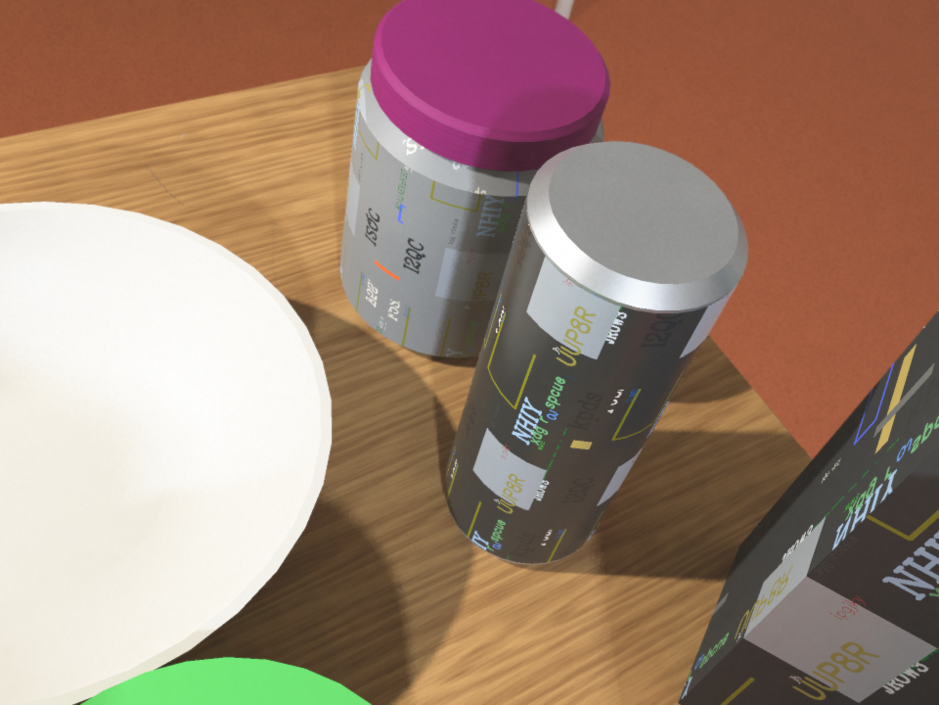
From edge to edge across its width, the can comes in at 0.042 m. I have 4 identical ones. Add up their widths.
0.168 m
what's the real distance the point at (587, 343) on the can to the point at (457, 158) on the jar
0.072 m
